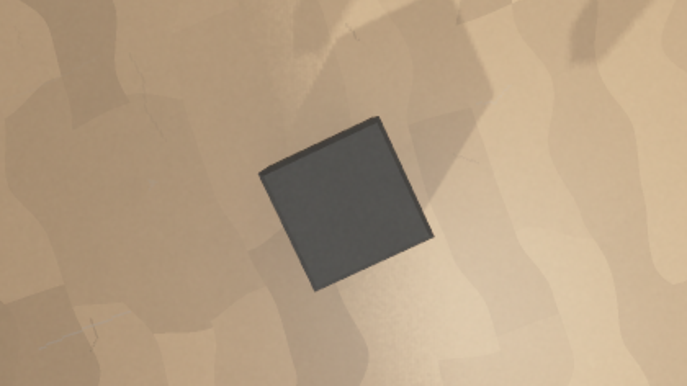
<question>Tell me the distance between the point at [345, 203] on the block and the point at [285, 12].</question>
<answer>0.065 m.</answer>
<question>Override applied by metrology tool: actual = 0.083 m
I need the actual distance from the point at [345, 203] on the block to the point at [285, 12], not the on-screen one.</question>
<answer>0.083 m.</answer>
